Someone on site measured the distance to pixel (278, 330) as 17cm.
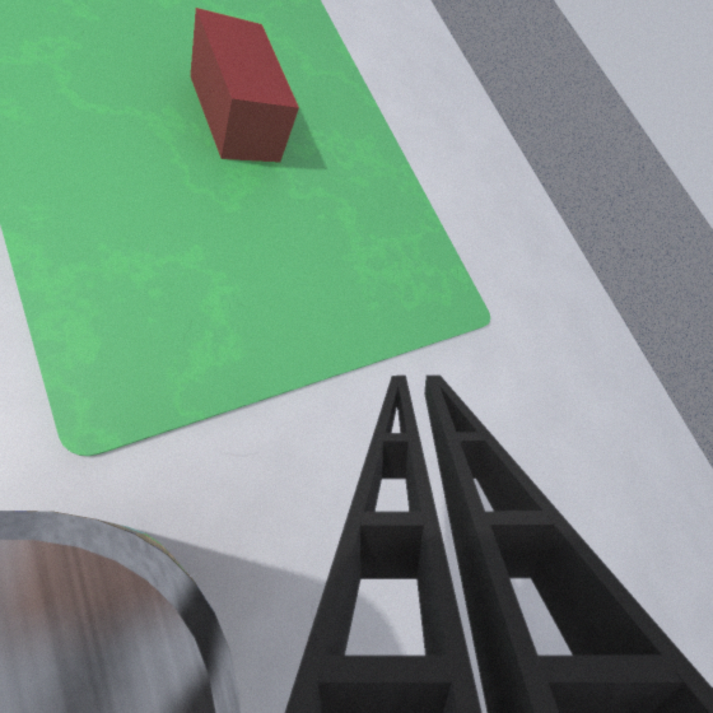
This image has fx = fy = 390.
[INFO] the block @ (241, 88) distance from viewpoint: 17cm.
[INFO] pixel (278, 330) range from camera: 17cm.
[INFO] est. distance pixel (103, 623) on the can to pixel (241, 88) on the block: 19cm.
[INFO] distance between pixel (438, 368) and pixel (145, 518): 14cm.
